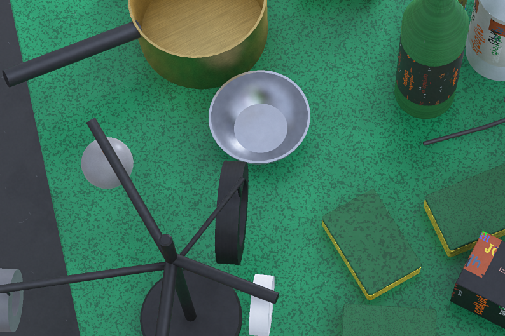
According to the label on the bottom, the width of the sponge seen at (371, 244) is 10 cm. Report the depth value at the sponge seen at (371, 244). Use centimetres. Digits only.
212
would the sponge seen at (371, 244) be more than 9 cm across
Yep
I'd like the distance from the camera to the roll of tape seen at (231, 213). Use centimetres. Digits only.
190
